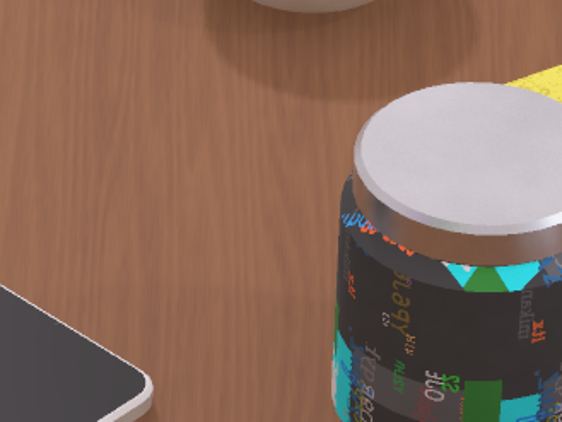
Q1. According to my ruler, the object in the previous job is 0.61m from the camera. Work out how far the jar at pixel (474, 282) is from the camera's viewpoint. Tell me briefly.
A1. About 1.35m.

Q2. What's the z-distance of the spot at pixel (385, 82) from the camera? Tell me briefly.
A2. About 1.56m.

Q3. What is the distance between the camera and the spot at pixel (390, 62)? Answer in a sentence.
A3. It's about 1.57m away.

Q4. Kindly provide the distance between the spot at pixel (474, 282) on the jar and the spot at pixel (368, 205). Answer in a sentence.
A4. The distance is about 0.04m.

